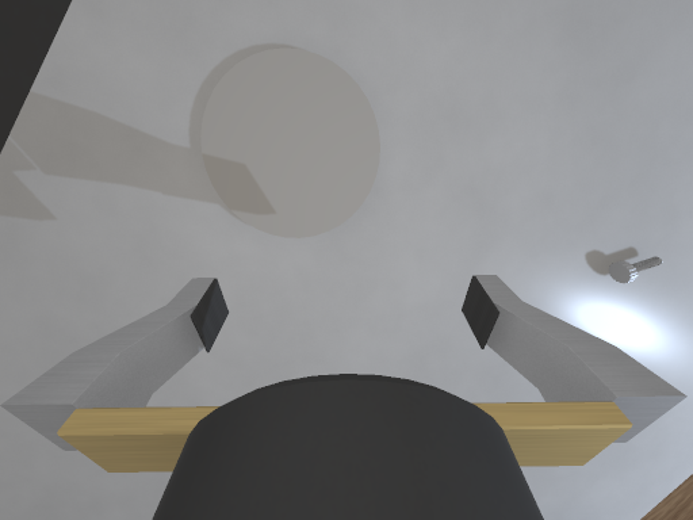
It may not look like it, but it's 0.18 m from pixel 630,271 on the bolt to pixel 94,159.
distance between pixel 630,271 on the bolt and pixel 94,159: 0.18 m.
